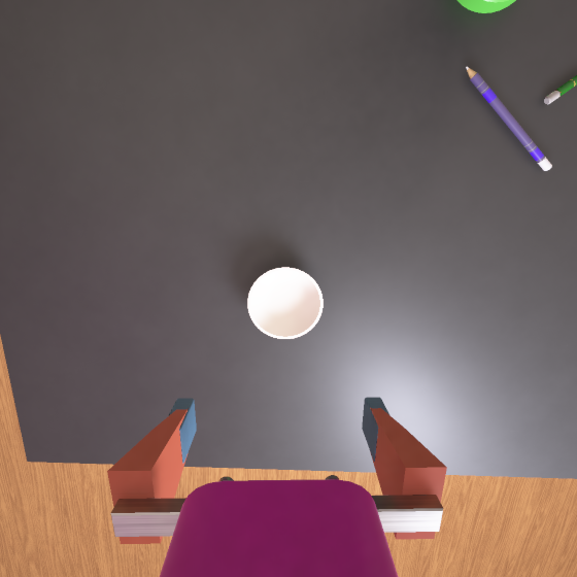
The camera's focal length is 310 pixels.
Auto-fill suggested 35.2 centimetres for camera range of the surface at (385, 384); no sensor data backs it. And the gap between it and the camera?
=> 41 centimetres
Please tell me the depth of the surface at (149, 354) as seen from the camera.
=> 39.3 centimetres
